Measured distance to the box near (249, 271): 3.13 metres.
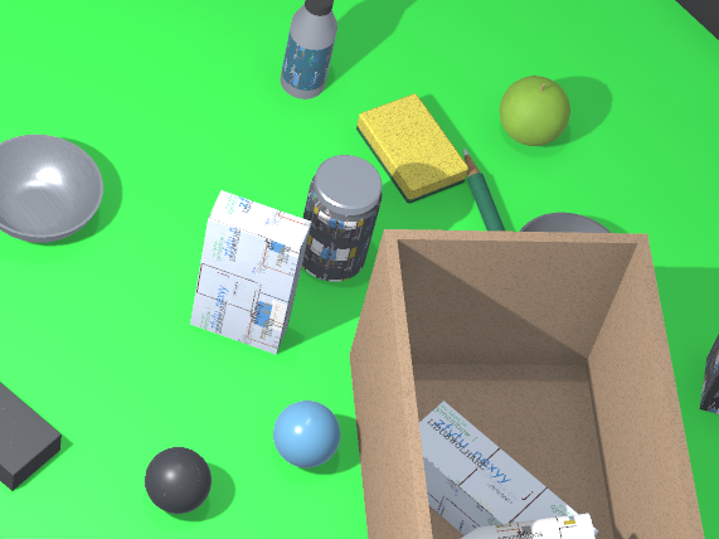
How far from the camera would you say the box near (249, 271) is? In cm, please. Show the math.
Distance from the camera ≈ 313.0 cm (your figure)
No estimate is needed, so the answer is 313.0 cm.
